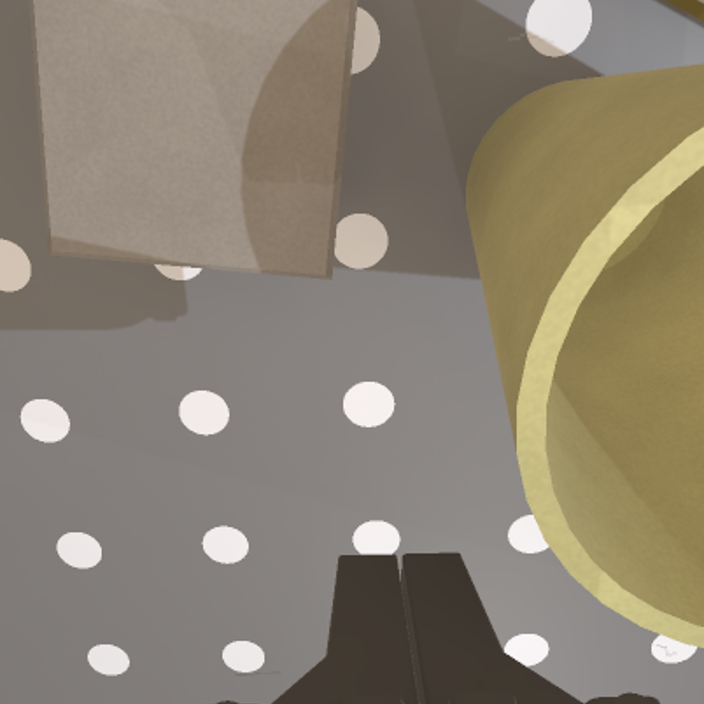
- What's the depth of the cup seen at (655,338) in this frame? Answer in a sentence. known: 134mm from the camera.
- That's 134mm.
